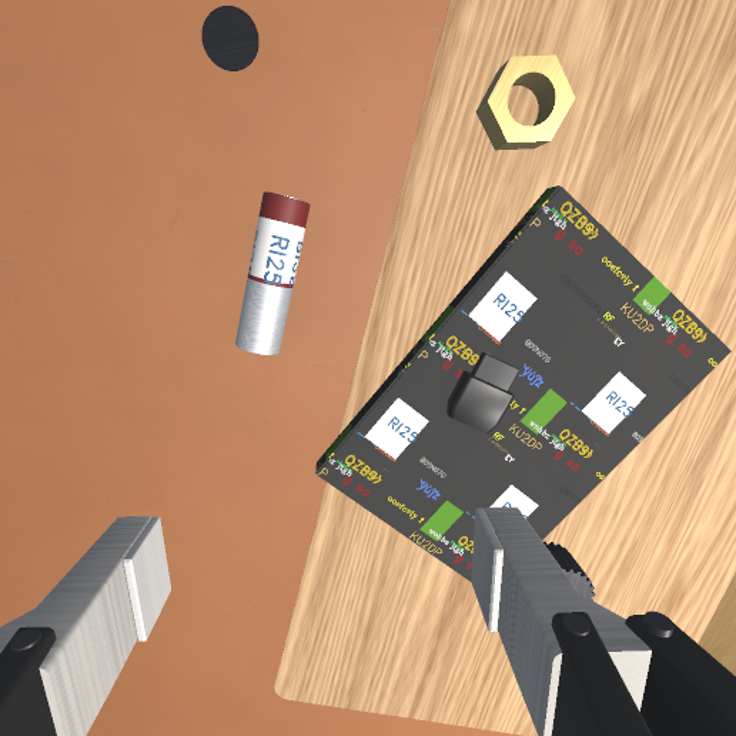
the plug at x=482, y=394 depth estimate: 22 cm
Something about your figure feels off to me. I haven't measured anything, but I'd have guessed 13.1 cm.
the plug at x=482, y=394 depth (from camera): 22 cm
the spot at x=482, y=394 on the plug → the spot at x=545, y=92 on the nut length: 13.4 cm
